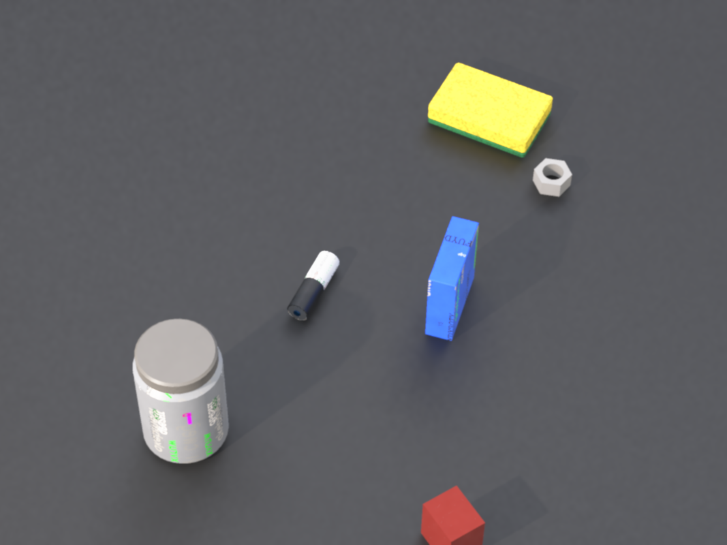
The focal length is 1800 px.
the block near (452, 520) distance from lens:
1.48m
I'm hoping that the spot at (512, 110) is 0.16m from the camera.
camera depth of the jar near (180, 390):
1.48m
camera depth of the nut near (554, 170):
1.77m
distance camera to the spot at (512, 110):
1.79m
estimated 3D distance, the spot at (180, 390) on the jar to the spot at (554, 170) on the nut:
0.49m
